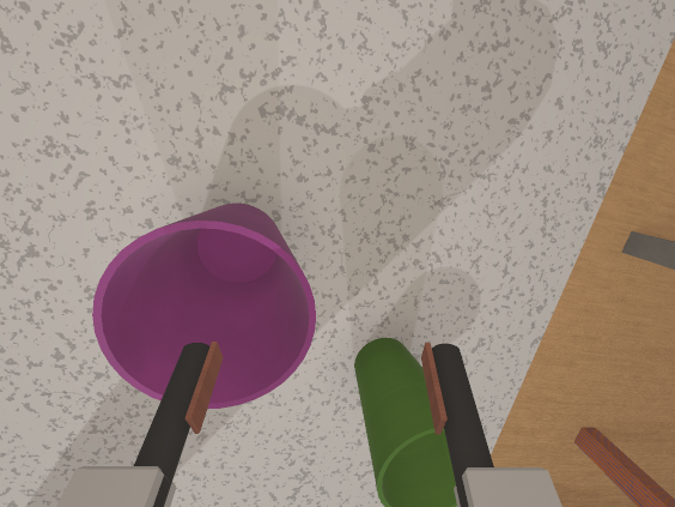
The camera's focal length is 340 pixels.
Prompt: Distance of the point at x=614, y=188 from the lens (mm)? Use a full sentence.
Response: Measured from the camera, the point at x=614, y=188 is 1353 millimeters away.

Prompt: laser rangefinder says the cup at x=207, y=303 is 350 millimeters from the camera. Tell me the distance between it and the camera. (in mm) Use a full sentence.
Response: The cup at x=207, y=303 sits 350 millimeters from the camera.

